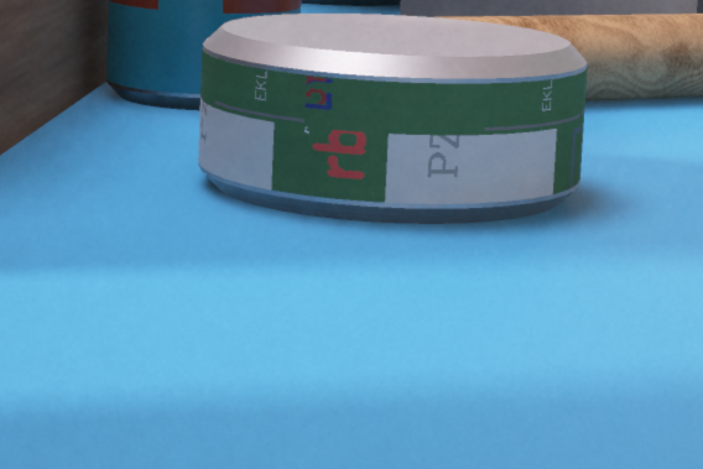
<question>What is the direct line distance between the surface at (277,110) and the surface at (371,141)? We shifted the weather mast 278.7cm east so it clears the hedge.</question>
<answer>2.1cm</answer>
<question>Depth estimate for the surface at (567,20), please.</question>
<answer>63.3cm</answer>
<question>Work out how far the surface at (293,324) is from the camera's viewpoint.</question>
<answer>37.3cm</answer>
